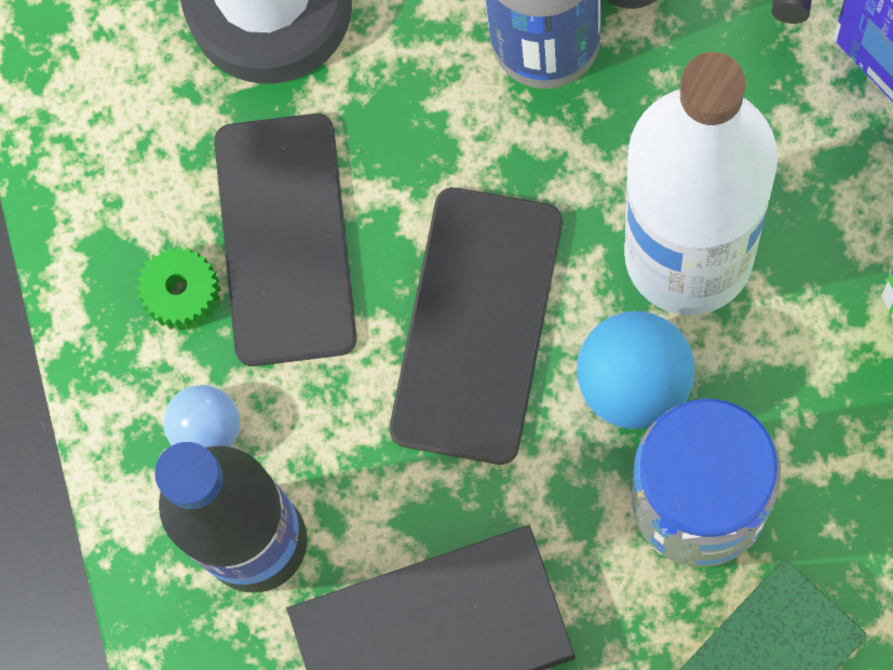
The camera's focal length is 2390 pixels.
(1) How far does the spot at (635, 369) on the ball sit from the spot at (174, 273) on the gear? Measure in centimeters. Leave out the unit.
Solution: 27.7
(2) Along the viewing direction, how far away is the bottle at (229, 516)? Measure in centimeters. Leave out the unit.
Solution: 119.3
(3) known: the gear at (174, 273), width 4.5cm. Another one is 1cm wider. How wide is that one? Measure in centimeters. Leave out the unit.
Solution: 5.5
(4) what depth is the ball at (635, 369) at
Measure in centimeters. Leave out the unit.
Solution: 131.2
